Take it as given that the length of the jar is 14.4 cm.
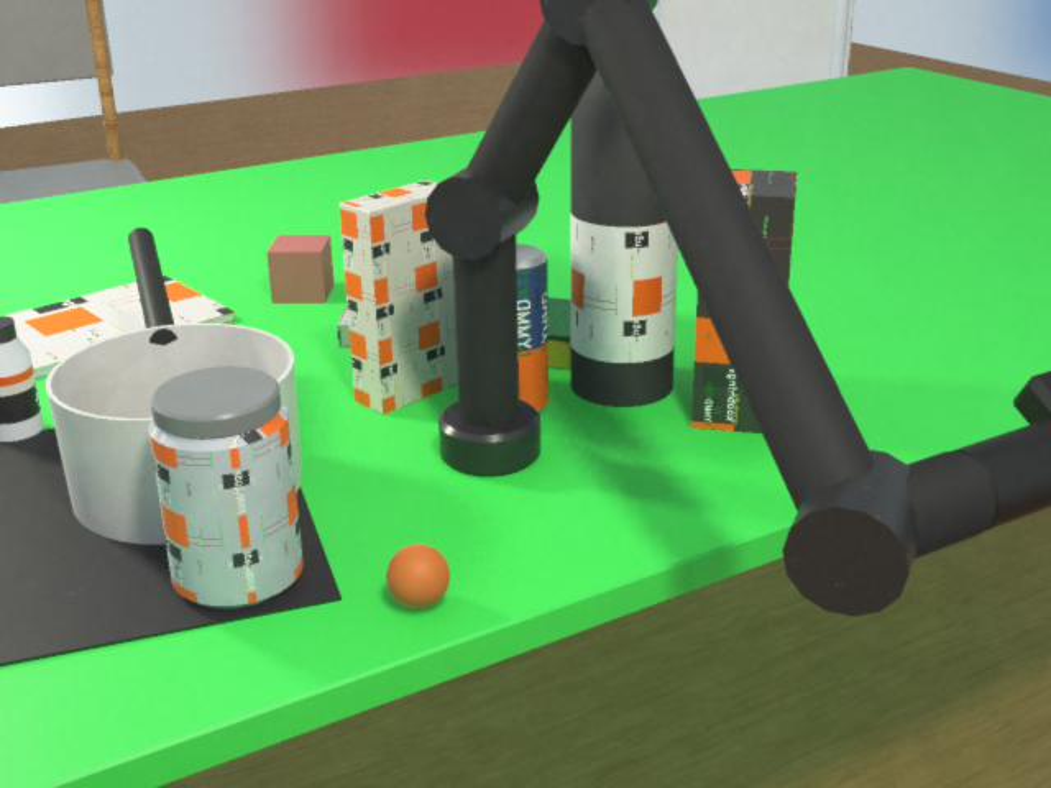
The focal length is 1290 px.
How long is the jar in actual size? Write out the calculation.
Physical size = 14.4 cm (as stated)
Answer: 14.4 cm
